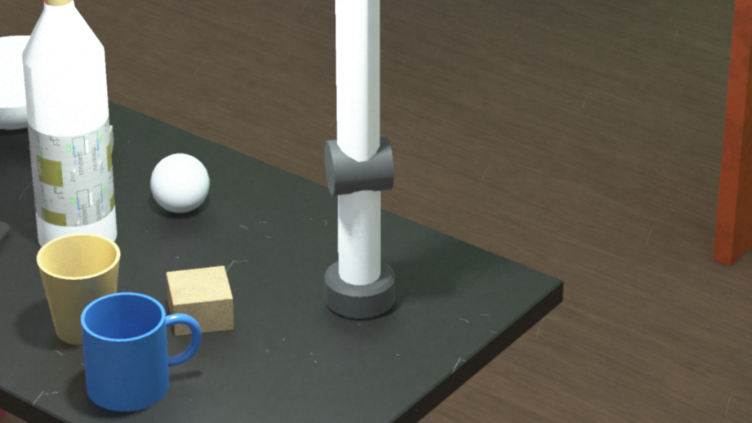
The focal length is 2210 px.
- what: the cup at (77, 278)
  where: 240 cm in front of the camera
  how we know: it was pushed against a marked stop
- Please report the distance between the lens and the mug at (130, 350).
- about 231 cm
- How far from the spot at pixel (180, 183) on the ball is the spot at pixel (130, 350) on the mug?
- about 37 cm
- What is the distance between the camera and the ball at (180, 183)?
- about 265 cm
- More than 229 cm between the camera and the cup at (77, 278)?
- yes
